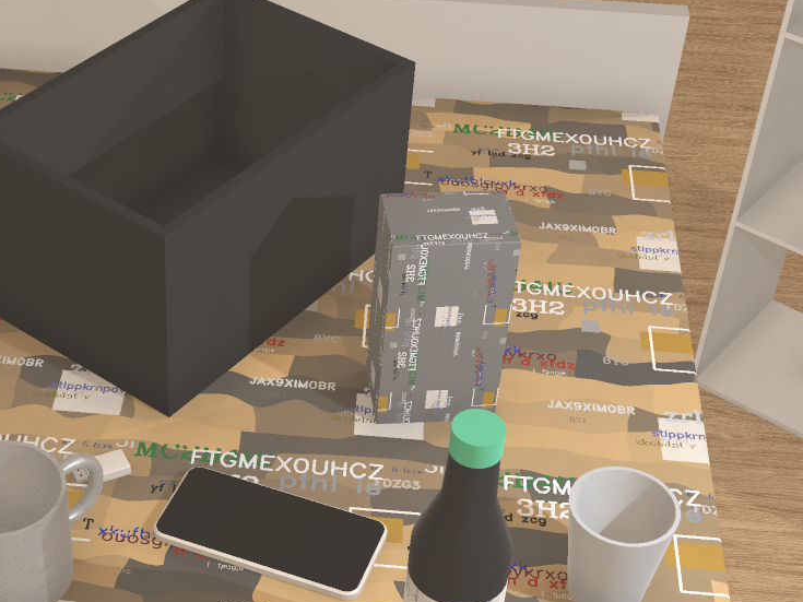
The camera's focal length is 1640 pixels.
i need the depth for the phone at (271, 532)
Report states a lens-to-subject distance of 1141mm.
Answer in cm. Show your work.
Distance from the camera ≈ 114.1 cm (your figure)
Answer: 114.1 cm
